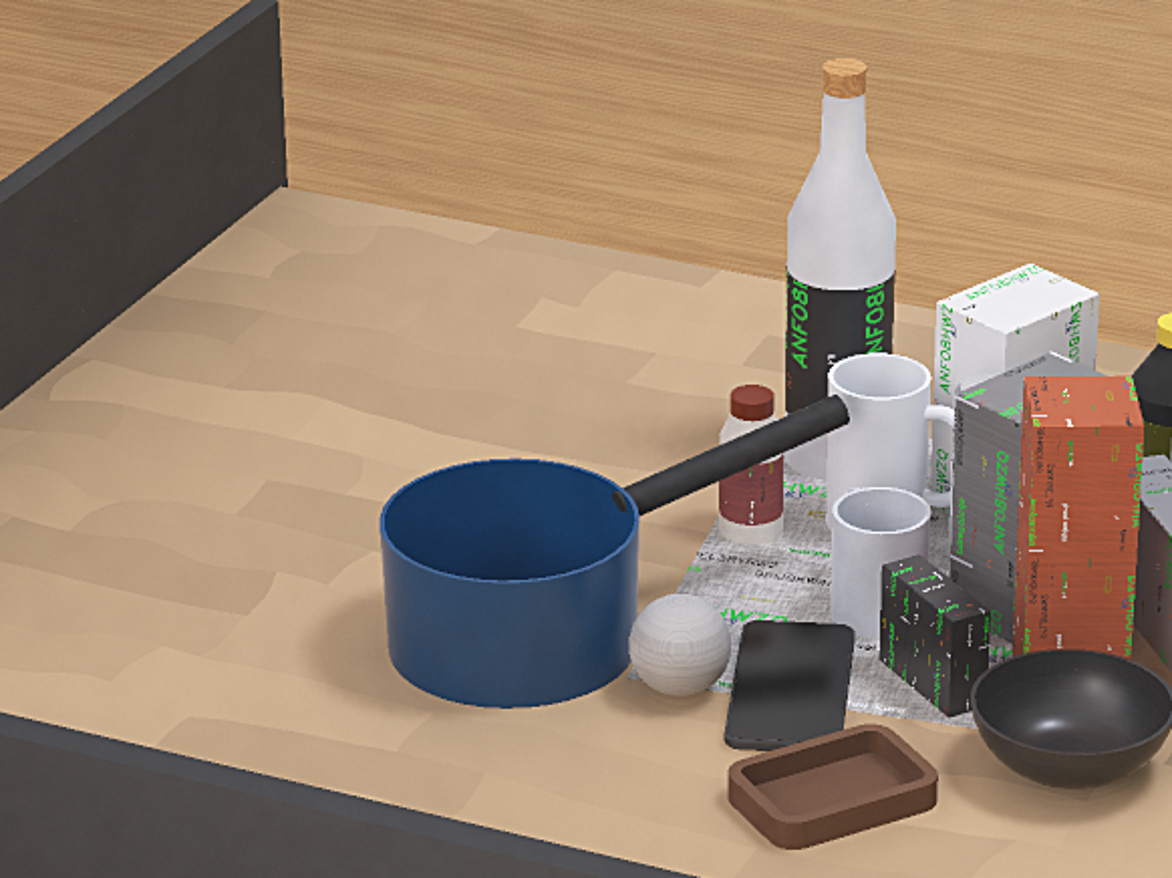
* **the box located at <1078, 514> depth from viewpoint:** 9.2 ft
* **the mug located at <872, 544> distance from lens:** 9.5 ft
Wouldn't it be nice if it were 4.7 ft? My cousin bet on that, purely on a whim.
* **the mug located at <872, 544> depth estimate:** 9.5 ft
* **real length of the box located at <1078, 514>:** 0.6 ft
